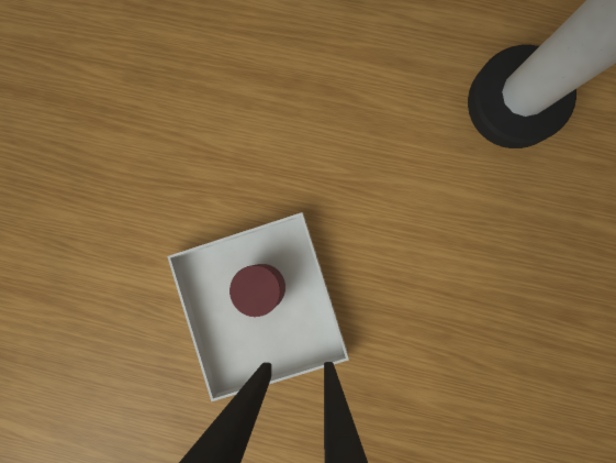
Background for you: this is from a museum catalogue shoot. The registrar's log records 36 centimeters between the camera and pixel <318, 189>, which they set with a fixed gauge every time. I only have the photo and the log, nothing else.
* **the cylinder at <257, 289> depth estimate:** 32.6 centimeters
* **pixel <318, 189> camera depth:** 36 centimeters
